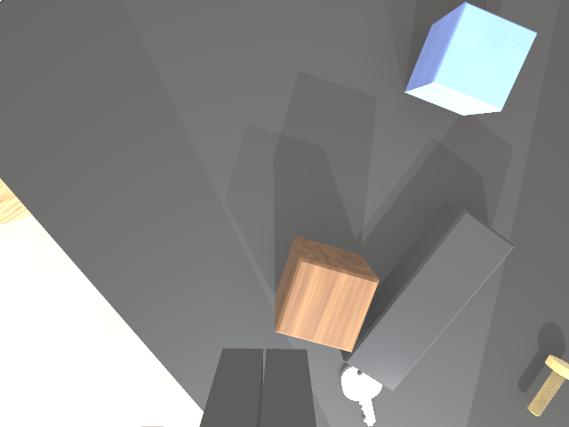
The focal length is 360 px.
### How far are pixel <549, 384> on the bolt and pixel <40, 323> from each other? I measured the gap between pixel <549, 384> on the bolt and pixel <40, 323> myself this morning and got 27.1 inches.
27.1 inches

